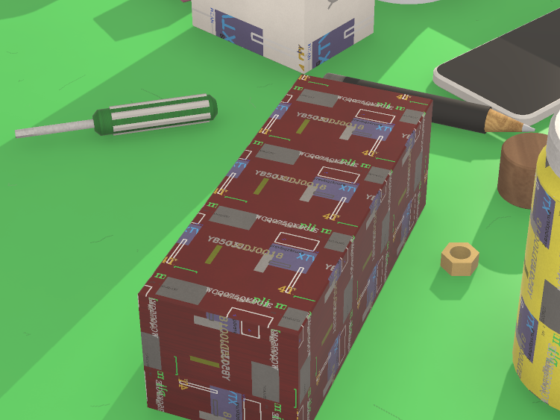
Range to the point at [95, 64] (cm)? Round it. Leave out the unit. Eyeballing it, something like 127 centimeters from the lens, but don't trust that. 82
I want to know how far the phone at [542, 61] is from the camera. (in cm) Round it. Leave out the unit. 80
